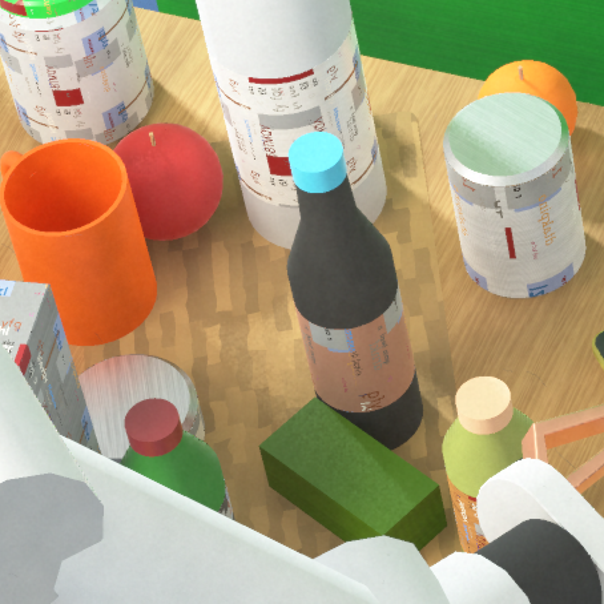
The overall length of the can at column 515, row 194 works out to 0.13m.
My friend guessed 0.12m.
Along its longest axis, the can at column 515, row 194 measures 0.13m.
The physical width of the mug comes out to 0.08m.
